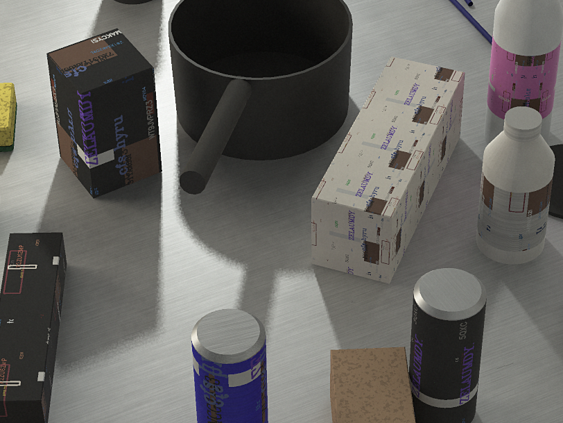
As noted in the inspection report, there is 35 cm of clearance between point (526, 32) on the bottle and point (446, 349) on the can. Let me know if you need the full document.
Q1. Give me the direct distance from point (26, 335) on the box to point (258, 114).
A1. Straight line: 31.5 cm.

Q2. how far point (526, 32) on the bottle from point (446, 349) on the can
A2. According to the information above, 35 cm.

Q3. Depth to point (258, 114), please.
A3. It's 149.1 cm away.

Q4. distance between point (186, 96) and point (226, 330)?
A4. It comes to 39.3 cm.

